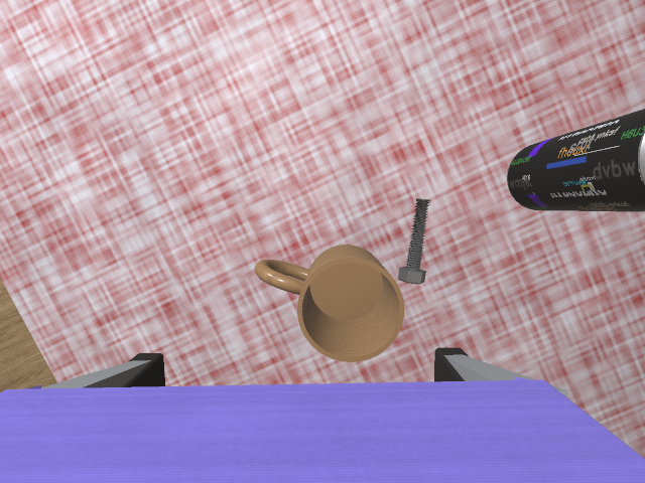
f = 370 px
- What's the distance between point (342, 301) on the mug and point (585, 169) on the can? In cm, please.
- 18.6 cm
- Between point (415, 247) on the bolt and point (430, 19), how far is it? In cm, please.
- 17.7 cm
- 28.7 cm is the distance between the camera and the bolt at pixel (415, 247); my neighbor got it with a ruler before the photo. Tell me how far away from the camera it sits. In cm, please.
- 28.7 cm
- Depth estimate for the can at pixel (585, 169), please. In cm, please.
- 20 cm
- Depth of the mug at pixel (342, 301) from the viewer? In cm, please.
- 30.3 cm
